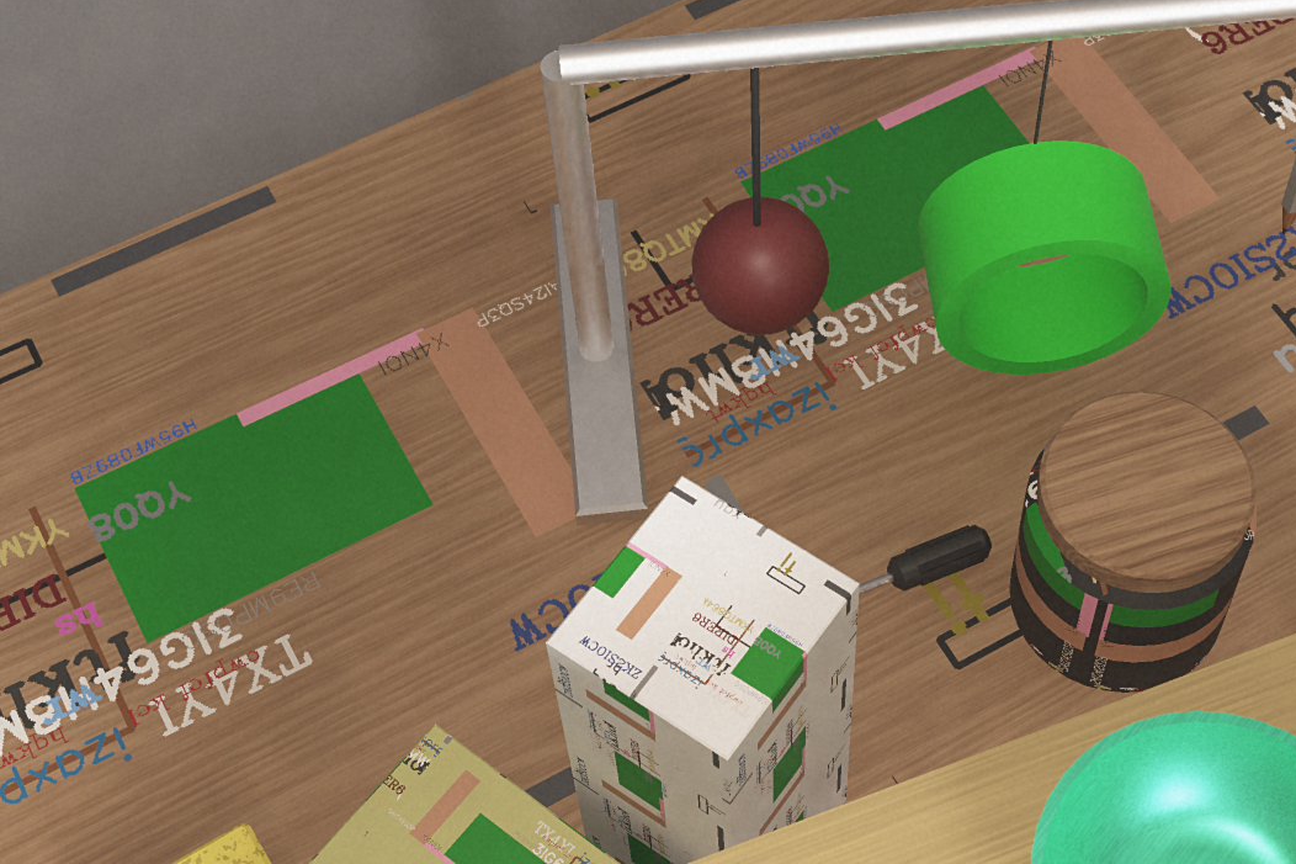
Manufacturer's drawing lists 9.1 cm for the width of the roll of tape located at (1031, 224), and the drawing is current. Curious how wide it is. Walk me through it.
Actual span = 9.1 cm (your figure)
Answer: 9.1 cm
